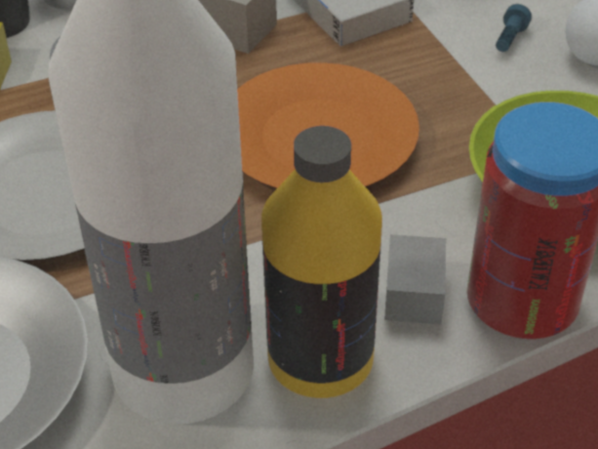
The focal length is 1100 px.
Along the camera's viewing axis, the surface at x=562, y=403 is 160.9 centimetres out.
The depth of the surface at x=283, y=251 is 58.5 centimetres.
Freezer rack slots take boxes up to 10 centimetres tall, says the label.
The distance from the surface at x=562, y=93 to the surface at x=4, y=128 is 41.8 centimetres.
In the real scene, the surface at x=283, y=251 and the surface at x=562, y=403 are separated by 112.5 centimetres, point to point.
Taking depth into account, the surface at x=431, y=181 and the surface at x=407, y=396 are 19.3 centimetres apart.
